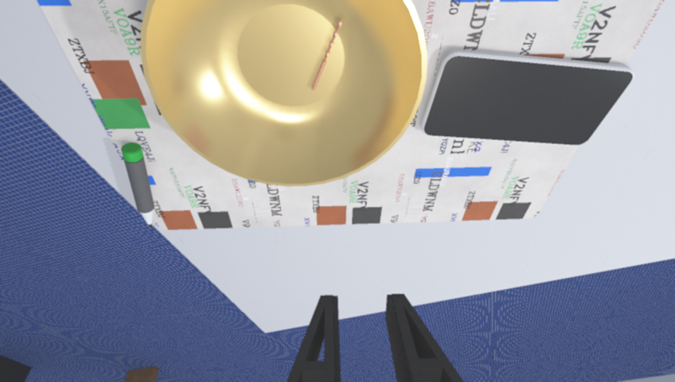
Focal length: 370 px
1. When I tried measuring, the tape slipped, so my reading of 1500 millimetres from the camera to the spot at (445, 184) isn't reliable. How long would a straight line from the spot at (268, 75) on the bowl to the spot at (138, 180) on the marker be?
About 155 millimetres, straight-line.
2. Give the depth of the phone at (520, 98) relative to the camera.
Maybe 293 millimetres.
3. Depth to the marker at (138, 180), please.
About 326 millimetres from the camera.
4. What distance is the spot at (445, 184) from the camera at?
About 368 millimetres.
